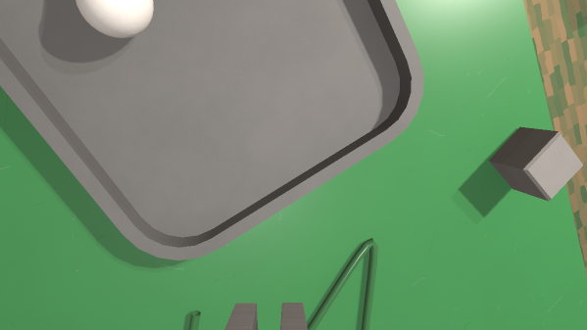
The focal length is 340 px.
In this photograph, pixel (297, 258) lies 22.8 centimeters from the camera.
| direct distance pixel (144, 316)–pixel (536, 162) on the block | 26.5 centimeters. |
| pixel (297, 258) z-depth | 22.8 centimeters. |
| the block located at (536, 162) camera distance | 20.9 centimeters. |
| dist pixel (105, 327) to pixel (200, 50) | 18 centimeters. |
